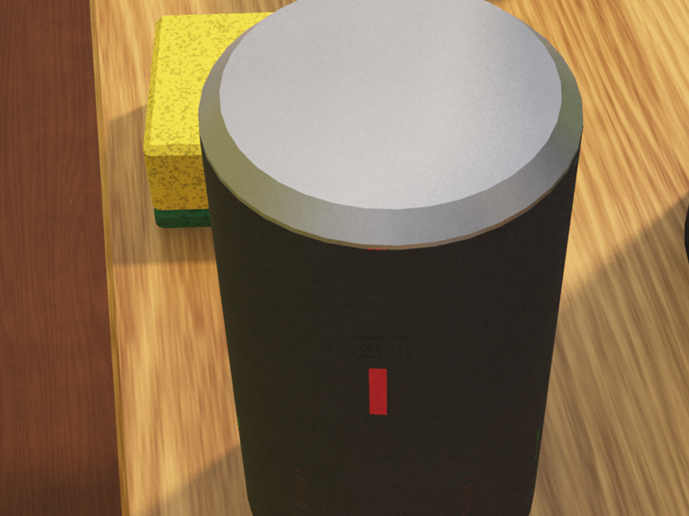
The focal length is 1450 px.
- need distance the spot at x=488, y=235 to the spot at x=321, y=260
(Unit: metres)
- Approximately 0.027 meters
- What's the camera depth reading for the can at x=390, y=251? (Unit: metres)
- Approximately 0.229 meters
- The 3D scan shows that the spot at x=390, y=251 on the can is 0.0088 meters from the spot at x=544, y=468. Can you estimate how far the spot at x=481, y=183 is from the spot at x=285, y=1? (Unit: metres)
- Approximately 0.242 meters
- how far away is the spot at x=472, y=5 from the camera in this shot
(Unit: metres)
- Approximately 0.261 meters
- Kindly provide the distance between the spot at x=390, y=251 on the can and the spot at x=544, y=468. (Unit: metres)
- 0.0088 meters can't be right. It looks like about 0.128 meters.
